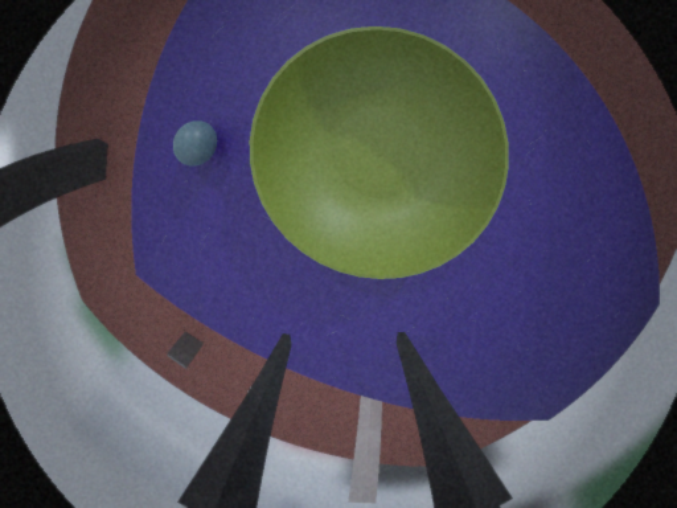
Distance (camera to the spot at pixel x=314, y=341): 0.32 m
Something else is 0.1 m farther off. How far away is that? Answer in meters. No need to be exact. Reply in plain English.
Going by the figure you gave, it's 0.42 m.
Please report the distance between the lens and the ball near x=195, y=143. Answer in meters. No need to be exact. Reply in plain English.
The depth is 0.17 m.
